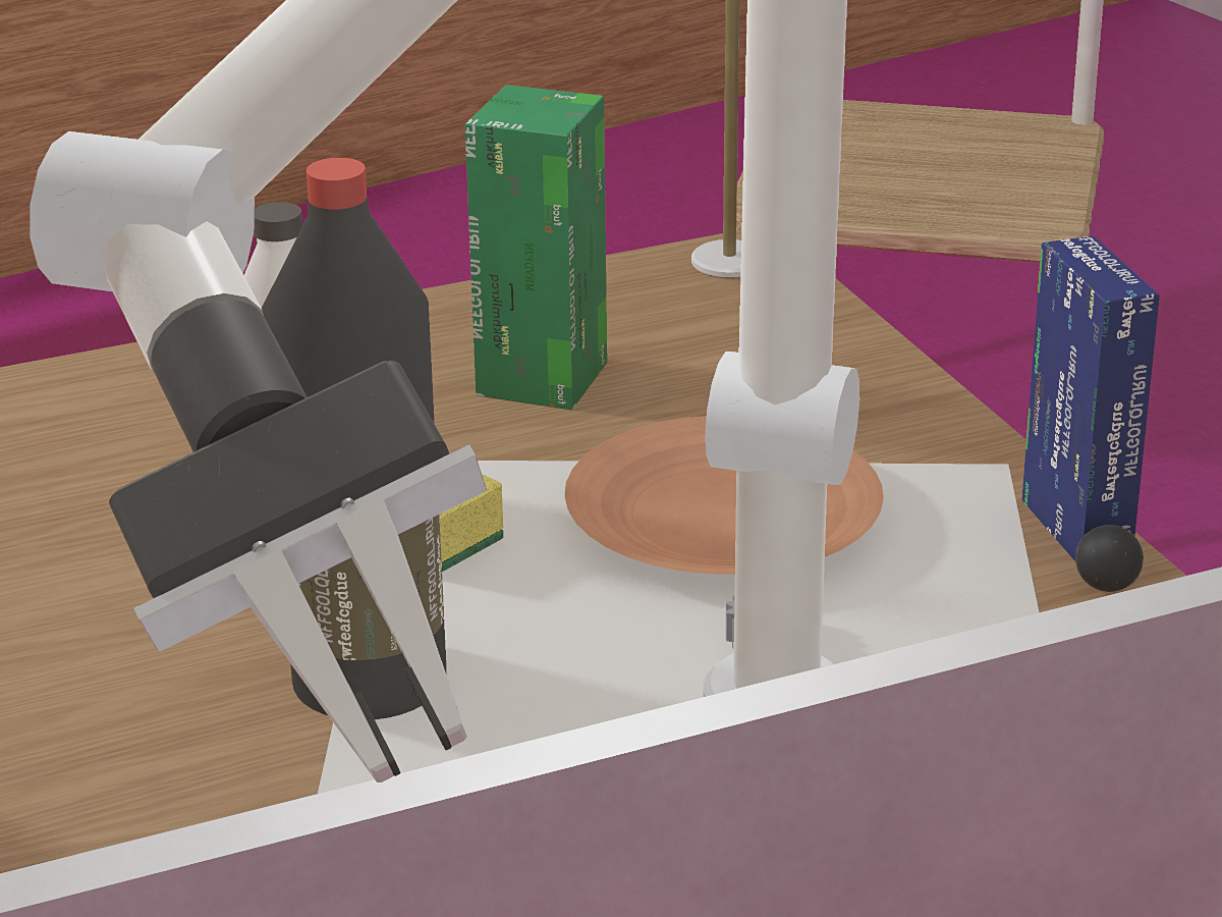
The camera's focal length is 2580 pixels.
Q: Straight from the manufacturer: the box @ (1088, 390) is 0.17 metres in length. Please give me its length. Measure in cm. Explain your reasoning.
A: Real size = 17.0 cm (given)
No estimate is needed, so the answer is 17.0 cm.
